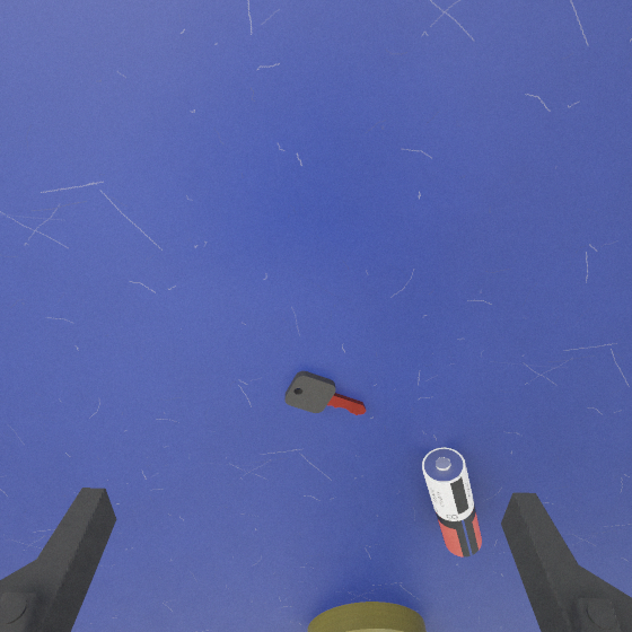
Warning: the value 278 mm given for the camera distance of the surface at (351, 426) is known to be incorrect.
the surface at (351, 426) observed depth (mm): 225
